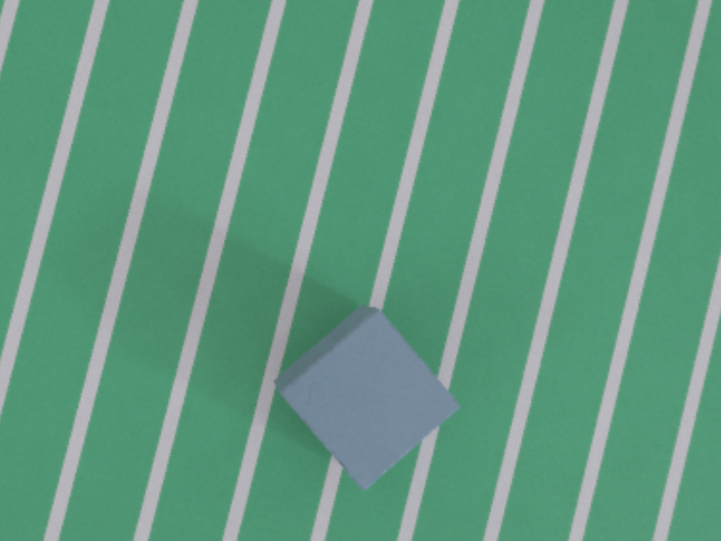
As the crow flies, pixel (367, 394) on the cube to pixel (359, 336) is 0.5 inches.
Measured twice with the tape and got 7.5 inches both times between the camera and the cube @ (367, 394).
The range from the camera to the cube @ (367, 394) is 7.5 inches.
